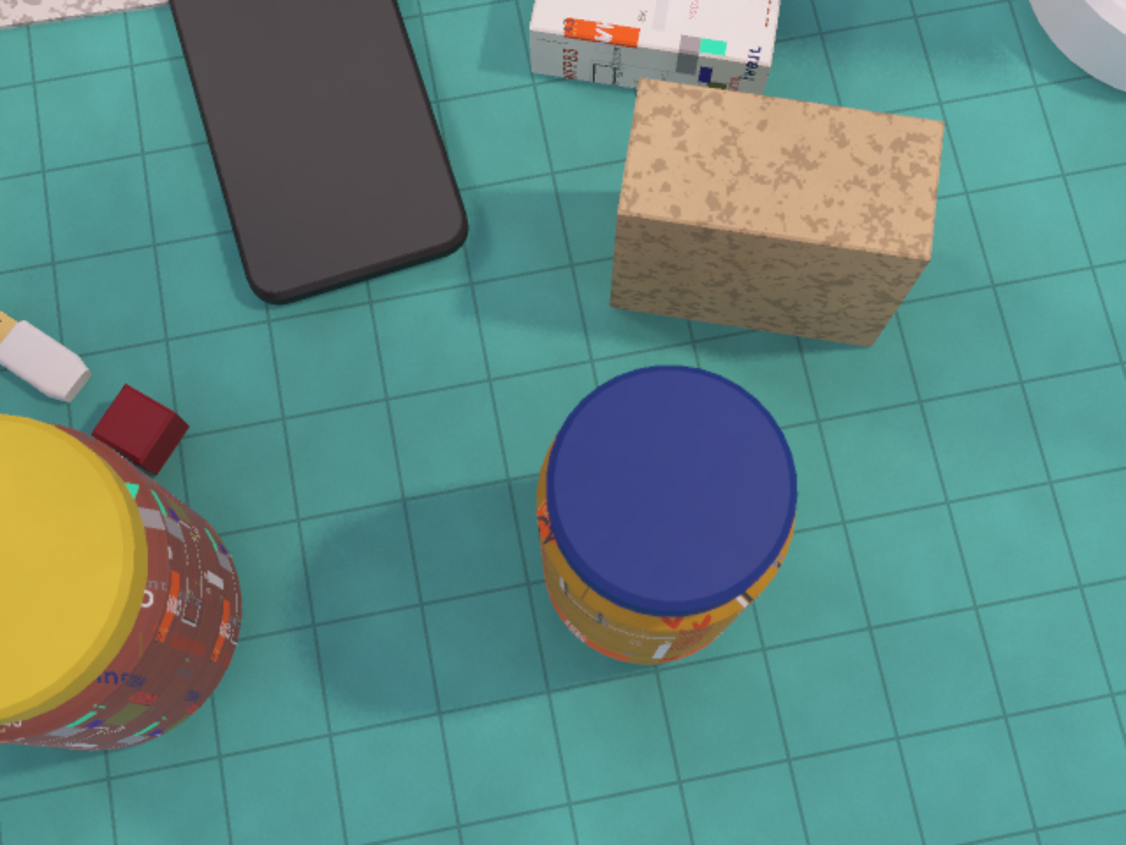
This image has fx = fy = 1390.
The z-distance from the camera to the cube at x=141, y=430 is 41.8 cm.
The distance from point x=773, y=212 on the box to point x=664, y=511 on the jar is 10.2 cm.
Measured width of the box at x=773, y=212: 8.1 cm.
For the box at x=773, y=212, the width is 8.1 cm.
